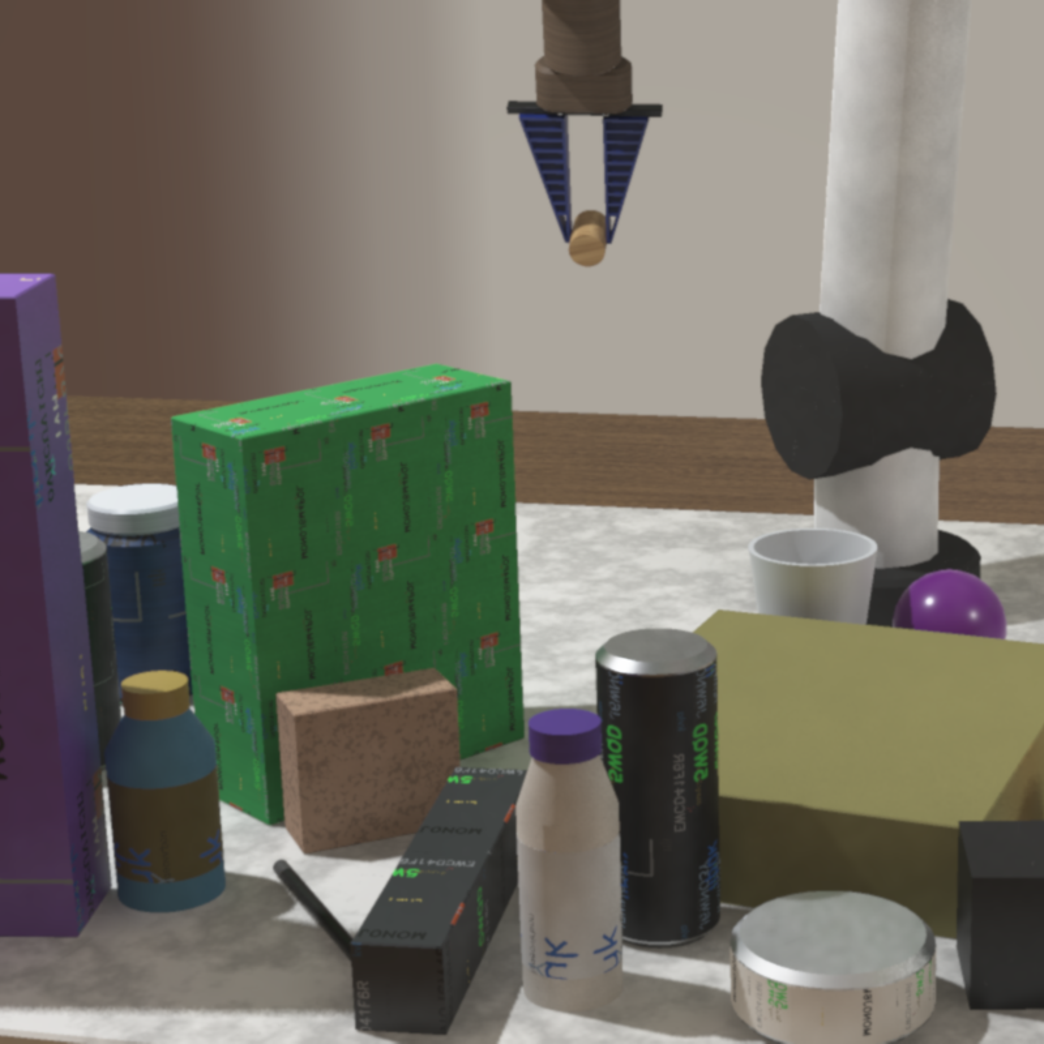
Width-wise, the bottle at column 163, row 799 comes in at 5 centimeters.
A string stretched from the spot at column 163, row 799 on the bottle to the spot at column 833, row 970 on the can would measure 32 centimeters.
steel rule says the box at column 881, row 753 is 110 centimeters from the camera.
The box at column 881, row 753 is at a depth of 110 centimeters.
